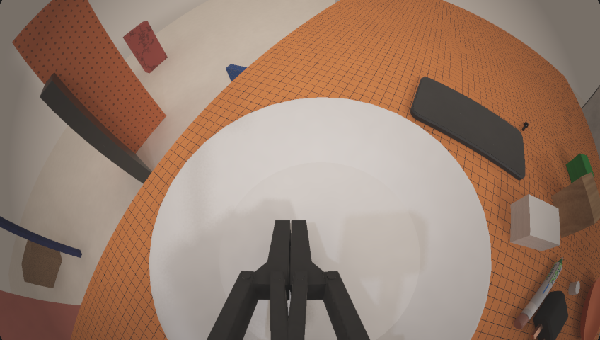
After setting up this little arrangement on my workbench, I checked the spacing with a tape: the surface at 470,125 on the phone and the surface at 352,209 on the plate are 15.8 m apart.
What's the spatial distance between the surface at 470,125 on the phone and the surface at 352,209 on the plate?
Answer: I think there's been a mix-up: it looks like 15.8 cm, not 15.8 m.
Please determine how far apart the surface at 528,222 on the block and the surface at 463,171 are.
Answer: around 8.5 cm
